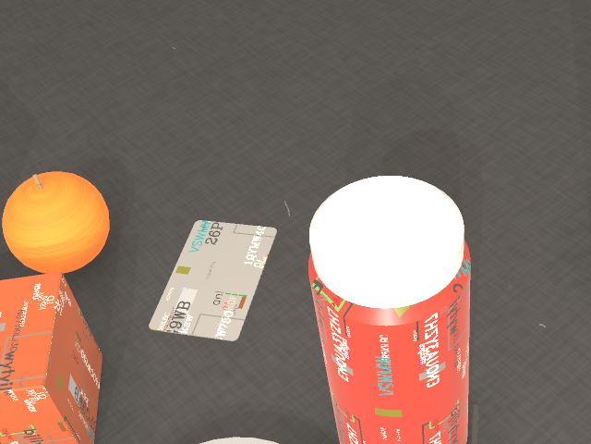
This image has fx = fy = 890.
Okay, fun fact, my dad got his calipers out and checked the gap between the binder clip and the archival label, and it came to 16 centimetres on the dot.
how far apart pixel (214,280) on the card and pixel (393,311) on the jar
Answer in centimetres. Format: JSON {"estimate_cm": 21.6}
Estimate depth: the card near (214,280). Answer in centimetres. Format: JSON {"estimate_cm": 52.3}
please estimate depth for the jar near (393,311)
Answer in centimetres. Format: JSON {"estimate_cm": 32.4}
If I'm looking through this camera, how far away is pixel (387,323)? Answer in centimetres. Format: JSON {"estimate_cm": 32.4}
